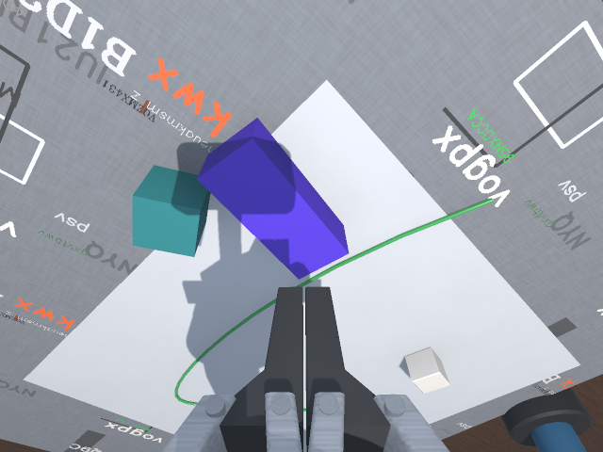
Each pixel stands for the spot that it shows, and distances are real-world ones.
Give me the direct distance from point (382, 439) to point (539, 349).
13.9 in or so.
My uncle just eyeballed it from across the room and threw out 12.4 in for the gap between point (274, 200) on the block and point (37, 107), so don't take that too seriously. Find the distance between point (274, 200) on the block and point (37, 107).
I'd say 5.7 in.
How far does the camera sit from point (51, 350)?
Estimated at 13.4 in.
